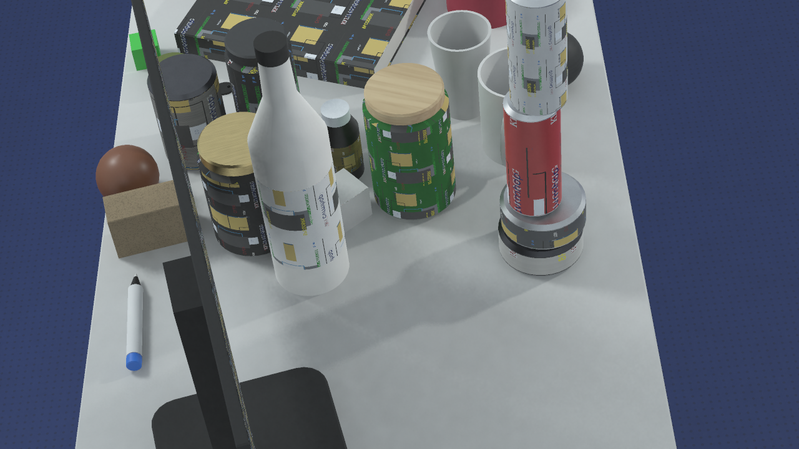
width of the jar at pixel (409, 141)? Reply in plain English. My estimate is 0.08 m.
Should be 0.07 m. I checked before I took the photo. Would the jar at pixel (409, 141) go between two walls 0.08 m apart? Yes.
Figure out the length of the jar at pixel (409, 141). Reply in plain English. It's 0.14 m long.
